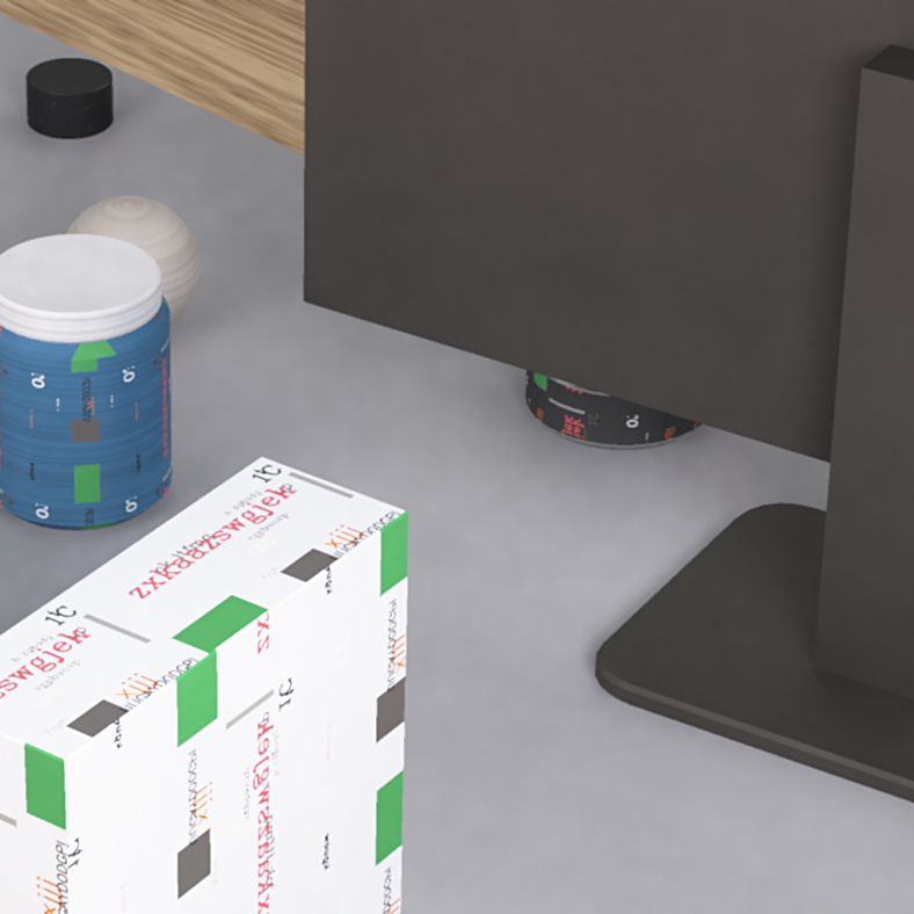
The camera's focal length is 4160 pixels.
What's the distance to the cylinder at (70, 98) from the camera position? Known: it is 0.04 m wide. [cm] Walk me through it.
Actual size = 4.0 cm (given)
Endpoints: (27, 98), (111, 98)
Apparent size = 111 - 27 = 84 px
Depth = focal length * actual size / apparent size = 4160 * 4.0 / 84 = 198.1 cm
